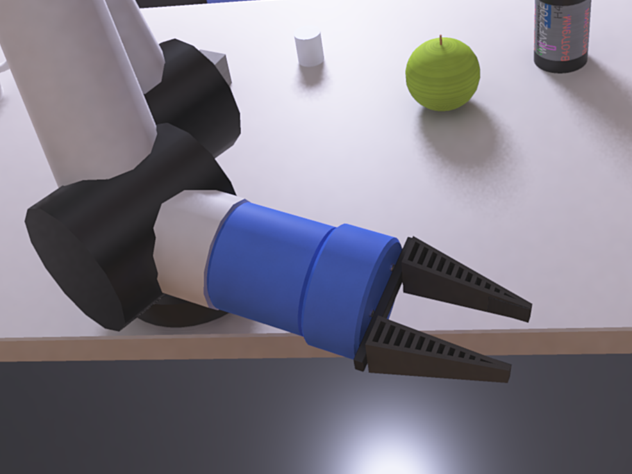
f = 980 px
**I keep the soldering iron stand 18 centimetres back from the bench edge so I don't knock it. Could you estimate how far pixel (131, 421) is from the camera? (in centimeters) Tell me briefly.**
Pixel (131, 421) sits 161.3 centimetres from the camera.

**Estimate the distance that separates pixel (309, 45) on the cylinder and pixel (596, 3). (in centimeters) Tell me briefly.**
The 3D distance between pixel (309, 45) on the cylinder and pixel (596, 3) comes to 32.4 centimetres.

